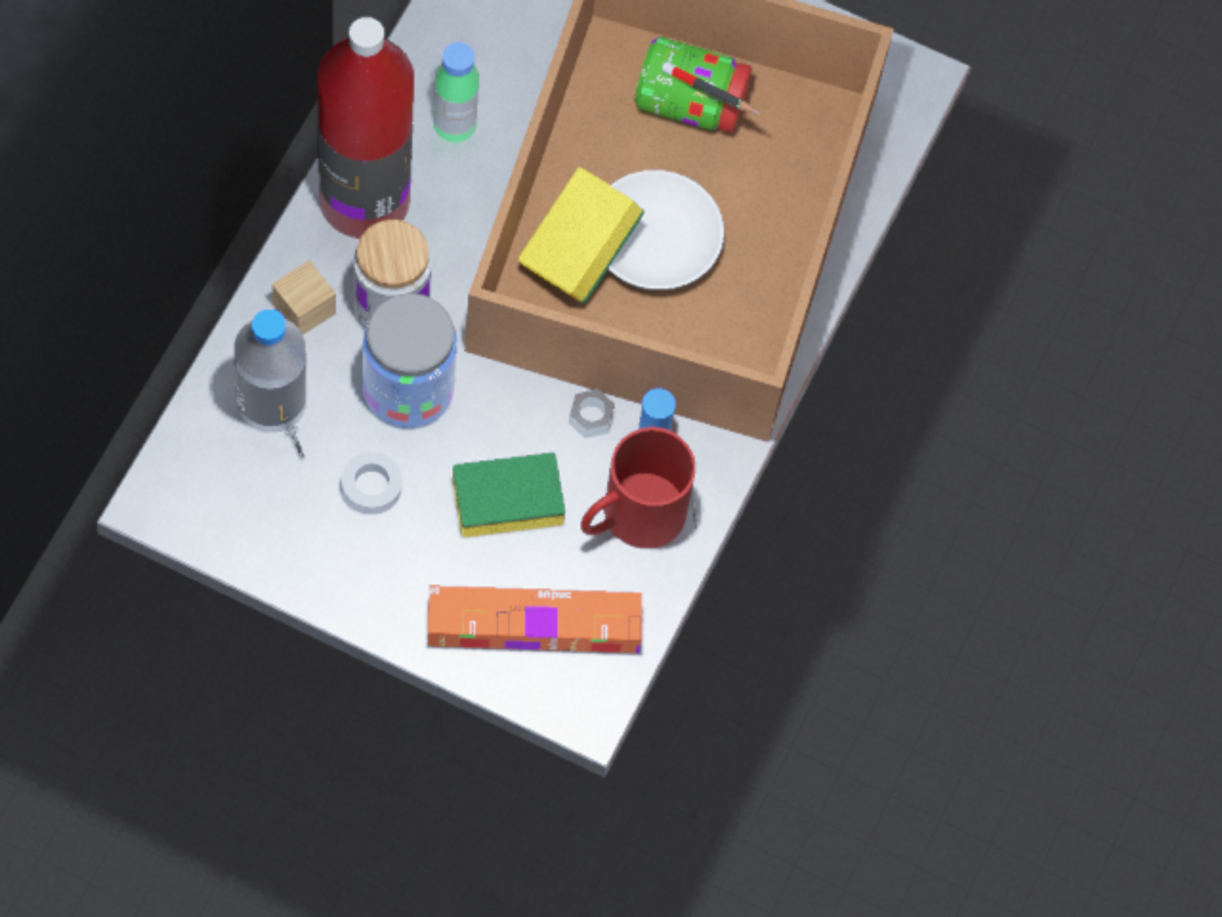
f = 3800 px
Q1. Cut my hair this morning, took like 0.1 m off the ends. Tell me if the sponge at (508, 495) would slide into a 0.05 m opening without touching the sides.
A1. Nope.

